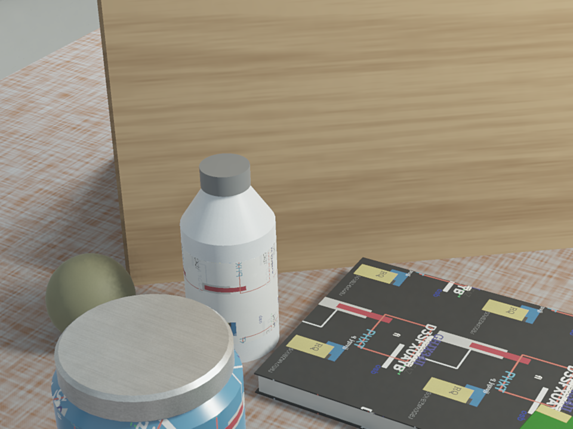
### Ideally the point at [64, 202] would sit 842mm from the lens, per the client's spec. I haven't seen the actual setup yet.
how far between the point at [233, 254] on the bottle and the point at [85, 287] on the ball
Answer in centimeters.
About 9.8cm.

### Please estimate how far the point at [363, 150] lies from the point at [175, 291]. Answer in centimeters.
About 15.9cm.

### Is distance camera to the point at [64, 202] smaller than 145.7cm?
Yes.

